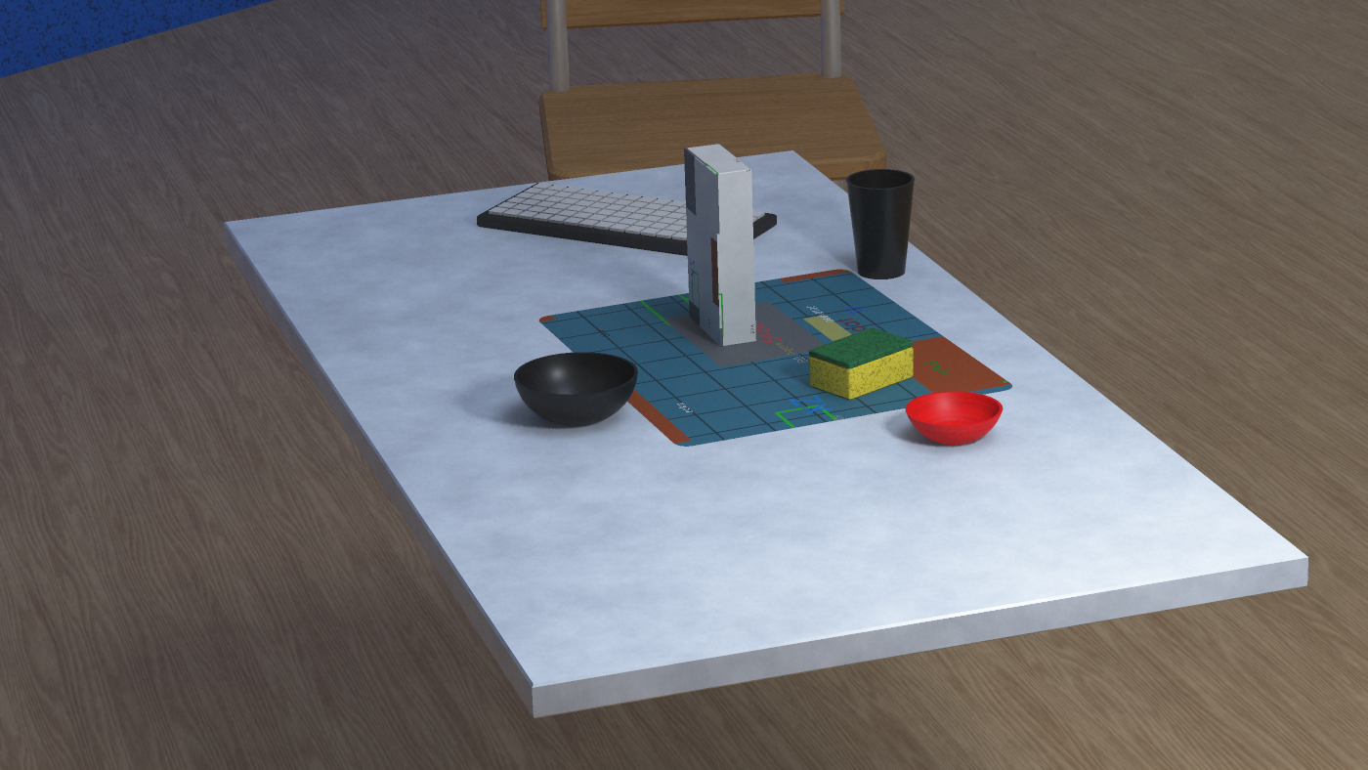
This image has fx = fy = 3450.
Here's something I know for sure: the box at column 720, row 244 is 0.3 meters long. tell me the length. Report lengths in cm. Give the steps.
Physical size ≈ 30.0 cm (your figure)
Answer: 30.0 cm
